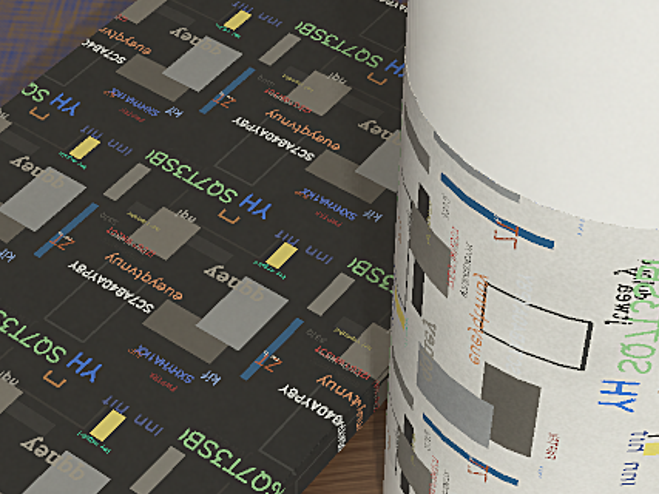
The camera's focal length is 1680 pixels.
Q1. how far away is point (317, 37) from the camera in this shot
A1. approximately 53.6cm

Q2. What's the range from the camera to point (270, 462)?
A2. approximately 42.3cm

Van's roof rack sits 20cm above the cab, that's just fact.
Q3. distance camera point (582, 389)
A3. approximately 31.6cm

